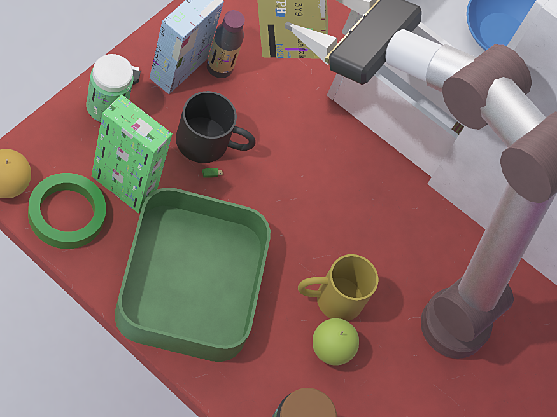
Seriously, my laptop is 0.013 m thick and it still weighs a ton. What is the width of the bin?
Looks like 0.19 m.
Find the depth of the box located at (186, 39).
The camera is 1.97 m from the box located at (186, 39).
